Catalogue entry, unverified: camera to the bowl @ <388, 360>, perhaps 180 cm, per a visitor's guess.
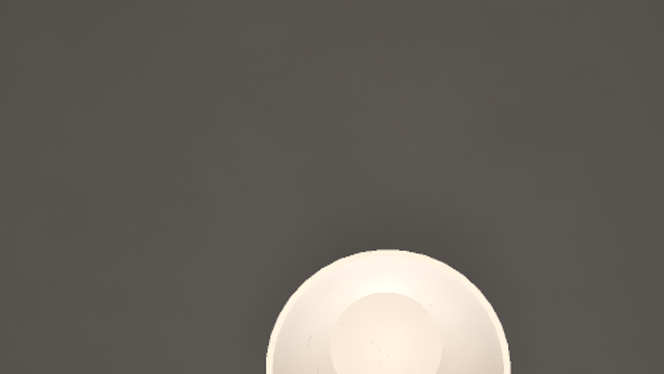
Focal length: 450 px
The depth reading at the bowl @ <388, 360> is 22.8 cm.
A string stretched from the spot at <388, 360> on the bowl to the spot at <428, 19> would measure 17.8 cm.
